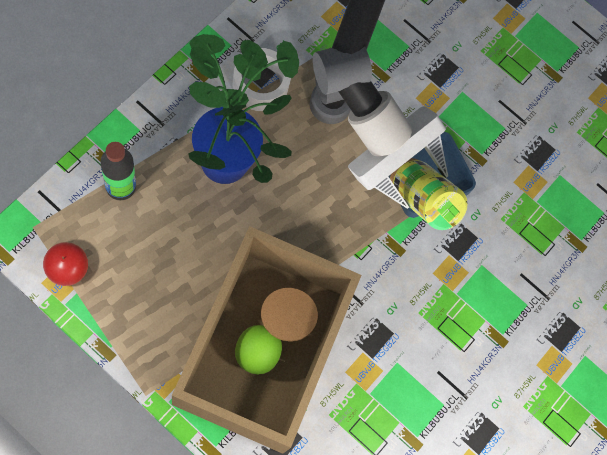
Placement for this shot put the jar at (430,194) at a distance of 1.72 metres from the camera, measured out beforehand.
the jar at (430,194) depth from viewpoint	1.72 metres
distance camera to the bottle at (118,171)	1.98 metres
